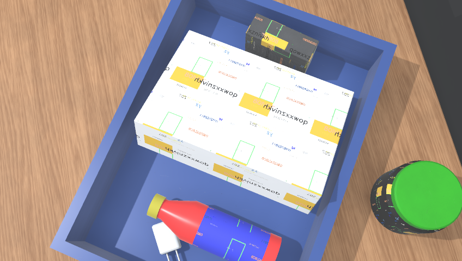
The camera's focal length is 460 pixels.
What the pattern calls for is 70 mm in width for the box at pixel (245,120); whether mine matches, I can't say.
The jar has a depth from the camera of 529 mm.
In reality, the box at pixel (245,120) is 234 mm wide.
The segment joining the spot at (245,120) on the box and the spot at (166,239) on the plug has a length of 186 mm.
